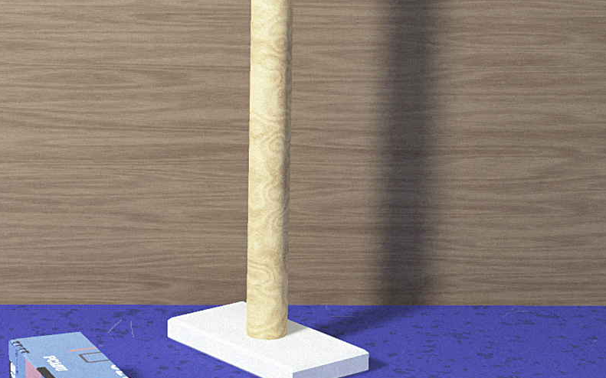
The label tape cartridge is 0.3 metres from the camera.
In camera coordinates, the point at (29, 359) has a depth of 1.5 metres.
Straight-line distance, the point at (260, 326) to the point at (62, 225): 0.2 metres.
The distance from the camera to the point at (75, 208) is 1.7 metres.
